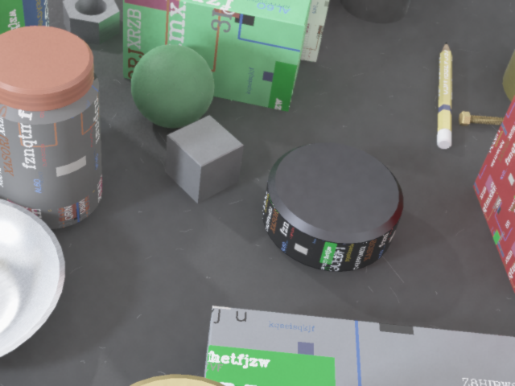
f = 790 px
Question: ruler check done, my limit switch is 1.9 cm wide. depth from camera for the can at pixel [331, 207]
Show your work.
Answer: Actual span ≈ 8.1 cm
Edges: (266, 193), (398, 220)
Span in the image = √((398 - 266)² + (220 - 193)²) = 135 px
Distance = focal length × actual span / span in the image = 790 × 8.1 / 135 = 47.4 cm
